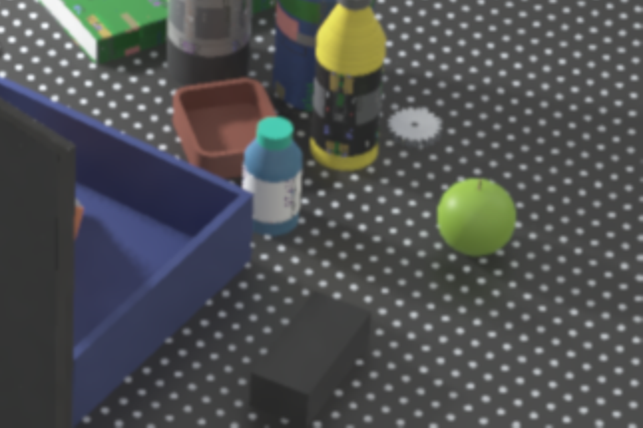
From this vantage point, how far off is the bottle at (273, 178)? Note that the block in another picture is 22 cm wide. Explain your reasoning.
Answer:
Real size ≈ 4.8 cm
Edges: (243, 176), (299, 176)
Size in the image = 299 - 243 = 56 px
Focal length ≈ 3630 px
Depth = focal length × real size / size in the image = 3630 × 4.8 / 56 = 311.1 cm
